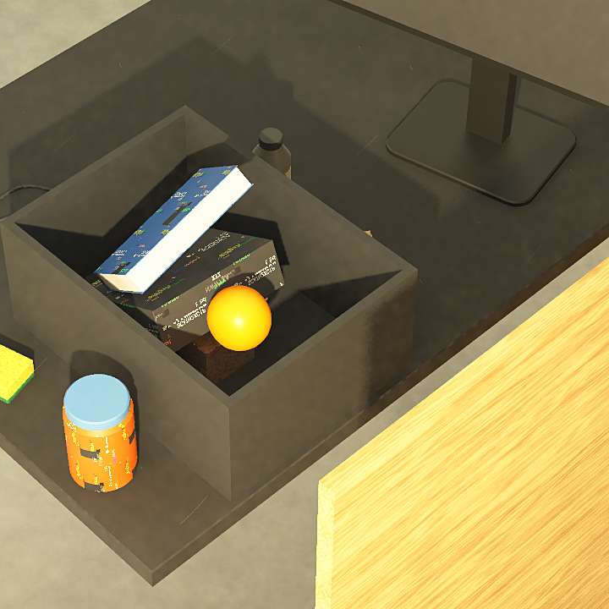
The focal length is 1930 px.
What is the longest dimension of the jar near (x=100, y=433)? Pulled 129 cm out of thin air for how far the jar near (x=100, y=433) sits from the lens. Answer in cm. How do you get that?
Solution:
Distance from the camera: about 220.6 cm
Opposite edges: (94, 374), (105, 491)
Apparent span = sqrt((105 - 94)^2 + (491 - 374)^2) = 118 px
Physical span = distance from the camera * apparent span / focal length = 220.6 * 118 / 1930 = 13.5 cm
